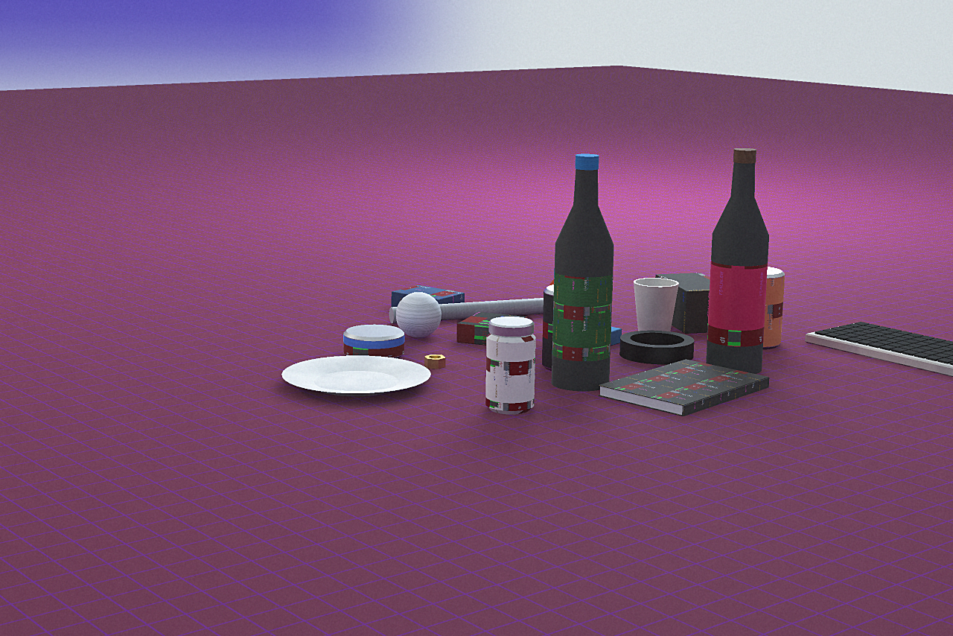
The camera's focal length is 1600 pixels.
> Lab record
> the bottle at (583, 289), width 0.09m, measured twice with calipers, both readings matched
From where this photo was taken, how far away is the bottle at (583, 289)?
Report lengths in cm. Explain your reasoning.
Physical size: about 9.0 cm (as stated)
Edges: (554, 271), (613, 273)
Apparent size = sqrt((613 - 554)^2 + (273 - 271)^2) = 59 px
Distance = focal length * physical size / apparent size = 1600 * 9.0 / 59 = 244.1 cm
